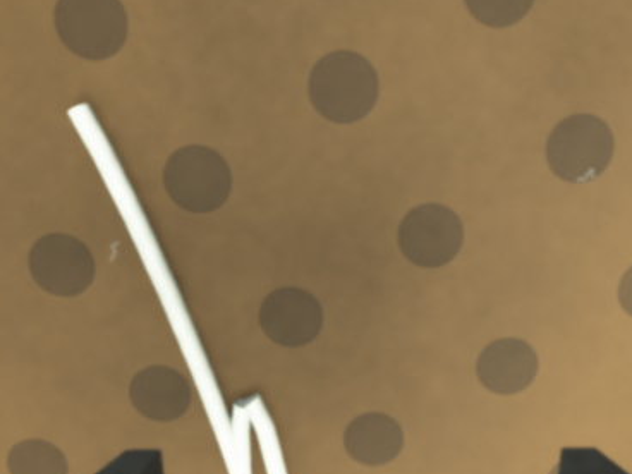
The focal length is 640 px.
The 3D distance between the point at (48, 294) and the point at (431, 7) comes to 6 inches.
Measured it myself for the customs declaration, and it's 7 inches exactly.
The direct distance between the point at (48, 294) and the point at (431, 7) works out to 7 inches.
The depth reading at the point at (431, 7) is 9 inches.
